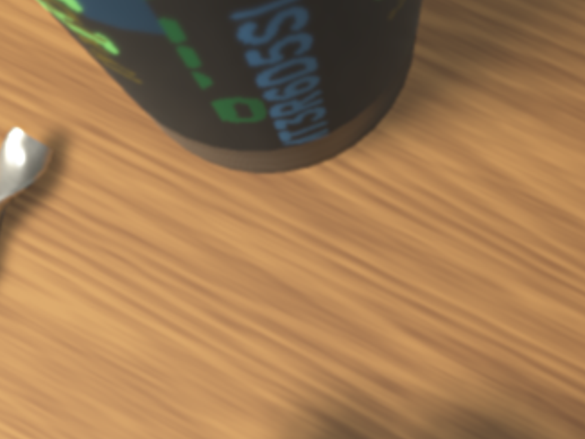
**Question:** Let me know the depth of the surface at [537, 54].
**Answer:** about 13cm

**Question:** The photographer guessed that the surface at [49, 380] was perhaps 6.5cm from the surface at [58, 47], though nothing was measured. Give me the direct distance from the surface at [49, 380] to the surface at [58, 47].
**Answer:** about 6.9cm

